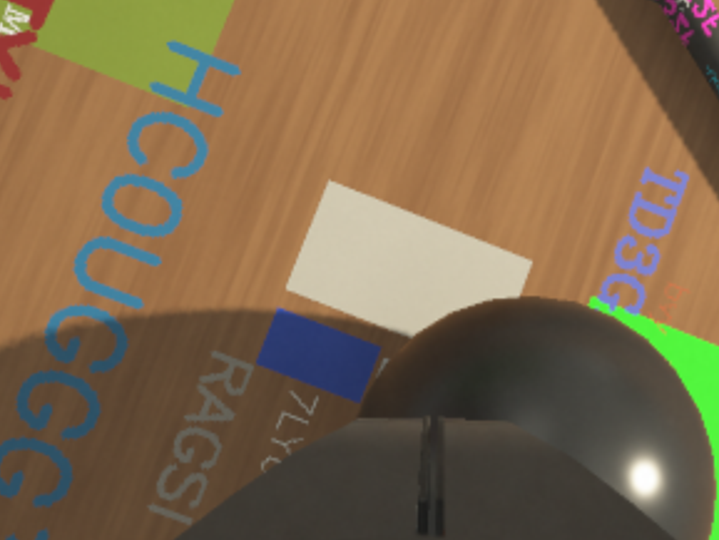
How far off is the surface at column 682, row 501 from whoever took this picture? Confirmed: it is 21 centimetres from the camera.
21 centimetres
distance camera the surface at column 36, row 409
26 centimetres
